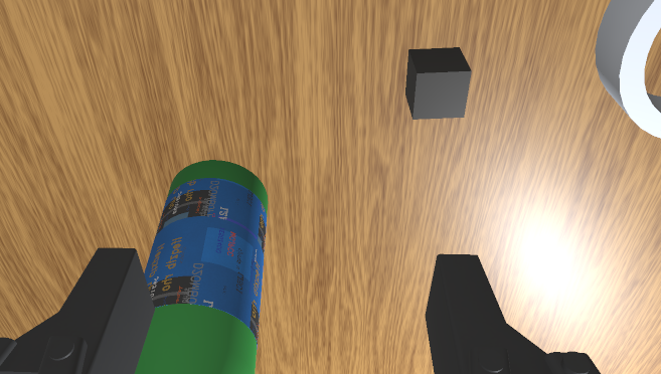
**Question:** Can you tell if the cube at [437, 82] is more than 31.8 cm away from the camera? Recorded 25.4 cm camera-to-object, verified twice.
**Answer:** No.

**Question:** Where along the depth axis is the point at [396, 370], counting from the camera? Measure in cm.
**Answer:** That's 45.5 cm.

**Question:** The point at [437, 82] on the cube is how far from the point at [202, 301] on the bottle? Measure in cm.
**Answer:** I get 14.5 cm.

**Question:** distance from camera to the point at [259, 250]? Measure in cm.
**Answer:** 28.2 cm from the camera.

